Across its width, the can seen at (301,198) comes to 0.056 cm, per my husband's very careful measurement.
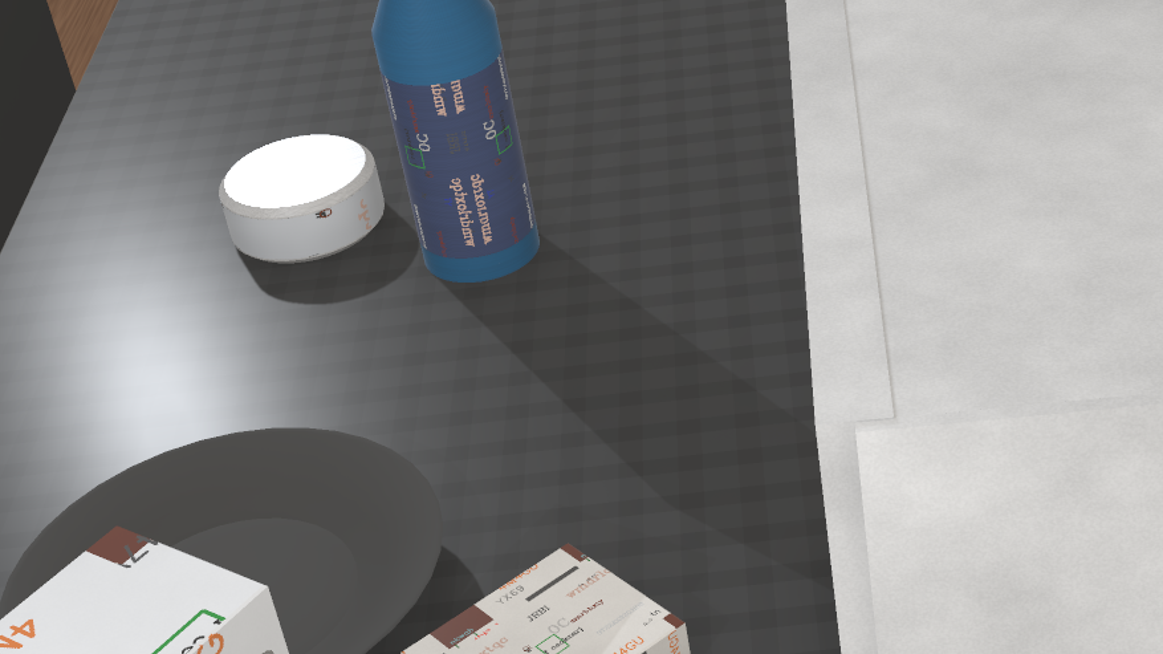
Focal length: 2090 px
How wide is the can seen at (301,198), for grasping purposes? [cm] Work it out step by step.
0.056 cm can't be right, so I'll go by the picture.
Depth ≈ 111.4 cm
Opposite edges: (226, 218), (379, 179)
Span in the image = √((379 - 226)² + (218 - 179)²) = 158 px
Physical span = depth × span in the image / focal length = 111.4 × 158 / 2090 = 8.4 cm
